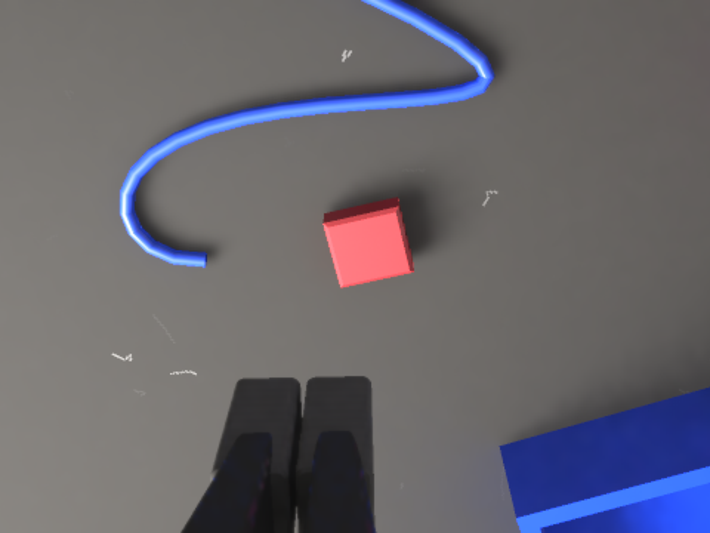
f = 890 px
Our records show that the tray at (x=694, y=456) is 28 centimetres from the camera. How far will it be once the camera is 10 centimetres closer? That would be 18 centimetres.
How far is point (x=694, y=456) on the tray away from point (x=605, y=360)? Straight line: 4.3 centimetres.
